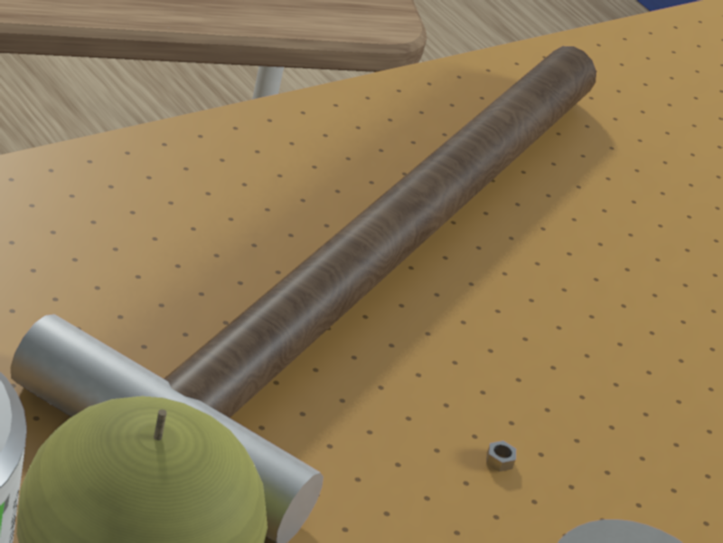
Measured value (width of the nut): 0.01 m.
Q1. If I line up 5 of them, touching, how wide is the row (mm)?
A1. That comes to 50 mm.

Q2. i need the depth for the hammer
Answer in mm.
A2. The distance between the lens and the hammer is 657 mm.

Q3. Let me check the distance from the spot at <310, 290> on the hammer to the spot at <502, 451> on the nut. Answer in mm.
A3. A straight line from the spot at <310, 290> on the hammer to the spot at <502, 451> on the nut would be 87 mm long.

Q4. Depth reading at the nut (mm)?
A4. The depth of the nut is 646 mm.

